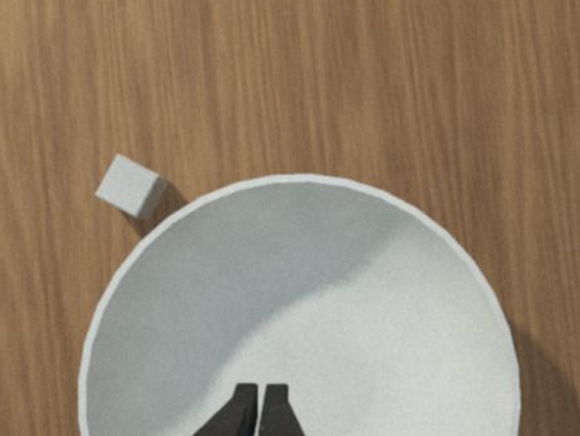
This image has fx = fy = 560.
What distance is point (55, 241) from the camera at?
10.8 inches
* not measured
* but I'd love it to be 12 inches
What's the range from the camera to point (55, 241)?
10.8 inches
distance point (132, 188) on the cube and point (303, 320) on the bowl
3.9 inches
